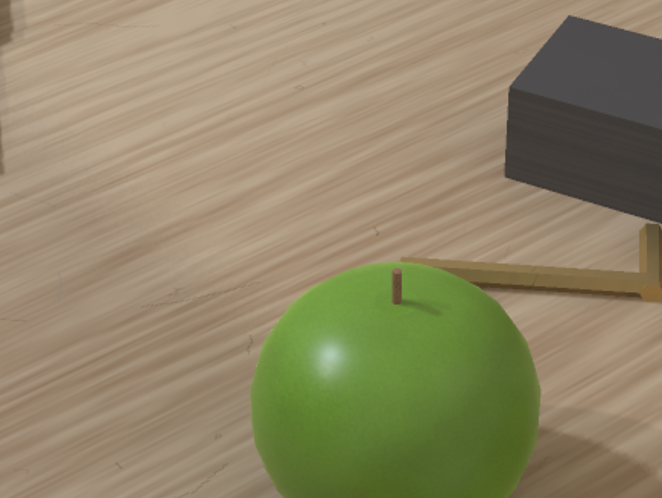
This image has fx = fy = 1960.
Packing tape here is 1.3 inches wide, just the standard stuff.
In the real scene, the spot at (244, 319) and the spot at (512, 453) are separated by 5 inches, point to point.
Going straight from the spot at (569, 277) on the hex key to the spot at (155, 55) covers 8 inches.
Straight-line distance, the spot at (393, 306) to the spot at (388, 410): 1 inch.
